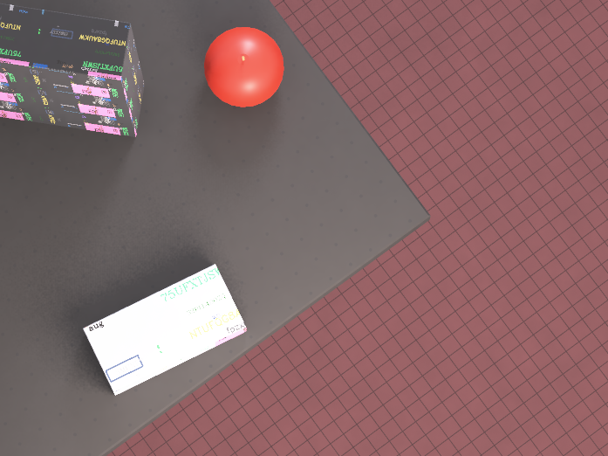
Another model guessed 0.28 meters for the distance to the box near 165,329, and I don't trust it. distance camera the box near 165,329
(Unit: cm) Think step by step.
Actual size ≈ 7.2 cm
Endpoints: (149, 296), (181, 362)
Apparent size = √((181 − 149)² + (362 − 296)²) = 73 px
Focal length ≈ 3340 px
Depth = focal length × actual size / apparent size = 3340 × 7.2 / 73 = 329.4 cm
